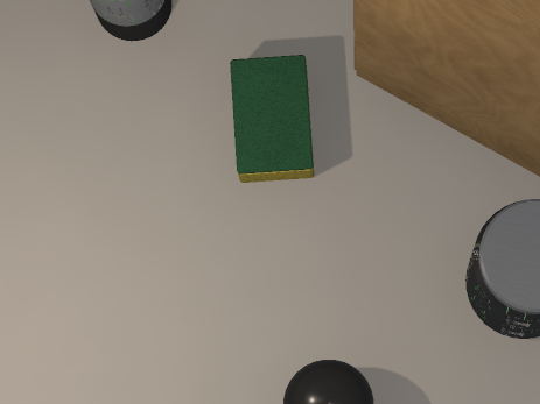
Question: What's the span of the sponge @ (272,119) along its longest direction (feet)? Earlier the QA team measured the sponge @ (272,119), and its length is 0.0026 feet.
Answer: 0.0026 feet can't be right. It looks like about 0.3 feet.

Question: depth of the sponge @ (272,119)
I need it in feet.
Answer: 4.7 feet.

